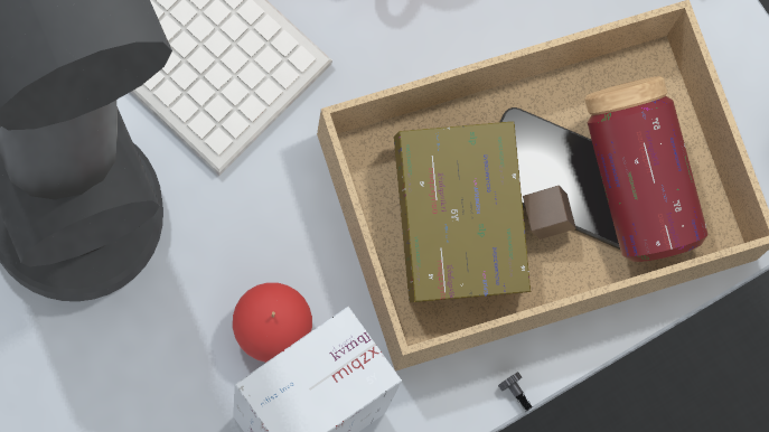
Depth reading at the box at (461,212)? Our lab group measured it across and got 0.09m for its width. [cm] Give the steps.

Actual size ≈ 9.0 cm (your figure)
Opposite edges: (401, 217), (522, 206)
Size in pixels = √((522 - 401)² + (217 - 206)²) = 121 px
Focal length ≈ 2210 px
Distance from the camera = focal length · actual size / size in pixels = 2210 · 9.0 / 121 = 164.4 cm
